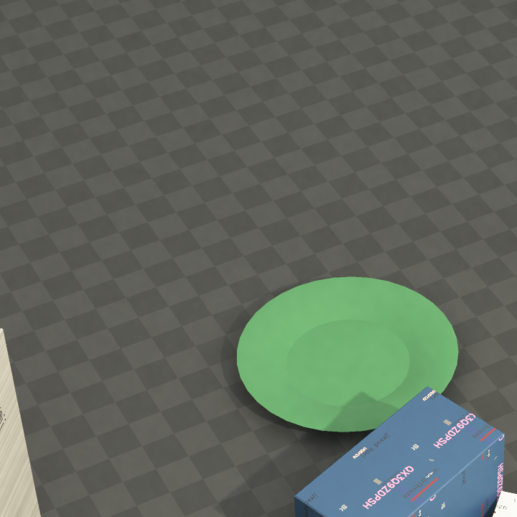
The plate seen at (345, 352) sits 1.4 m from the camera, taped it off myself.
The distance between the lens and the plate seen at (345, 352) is 1.4 m.
